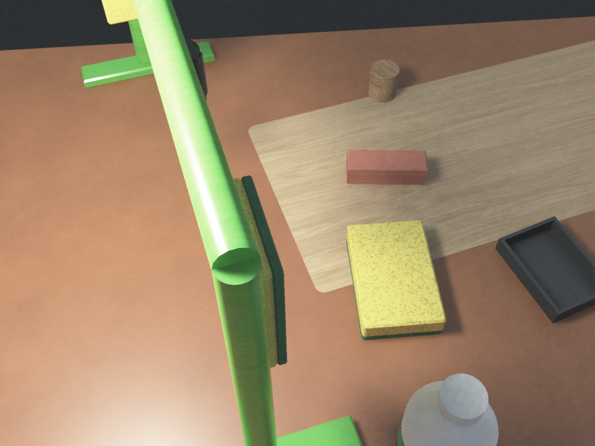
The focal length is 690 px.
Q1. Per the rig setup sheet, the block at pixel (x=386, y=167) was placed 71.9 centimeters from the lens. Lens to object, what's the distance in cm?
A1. 71.9 centimeters

